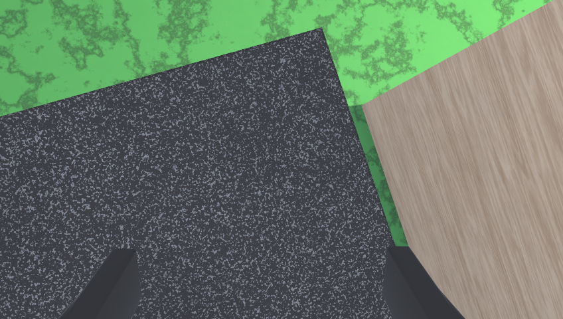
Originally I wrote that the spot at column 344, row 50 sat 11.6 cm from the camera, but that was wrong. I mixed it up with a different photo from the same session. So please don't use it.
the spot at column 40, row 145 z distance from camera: 20.2 cm
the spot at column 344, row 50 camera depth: 108.8 cm
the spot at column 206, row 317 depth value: 21 cm
